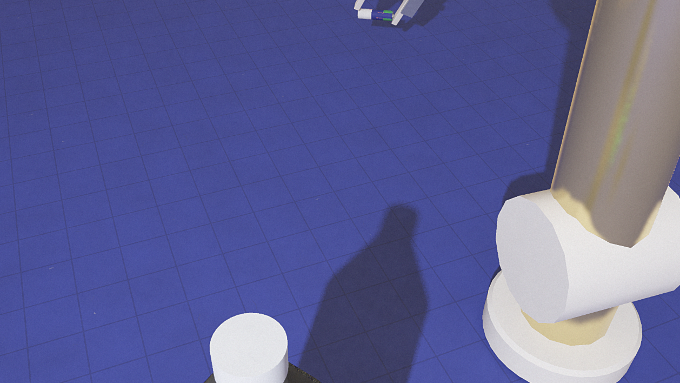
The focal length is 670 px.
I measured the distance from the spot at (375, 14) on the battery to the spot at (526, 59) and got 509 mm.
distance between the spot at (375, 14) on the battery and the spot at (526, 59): 509 mm
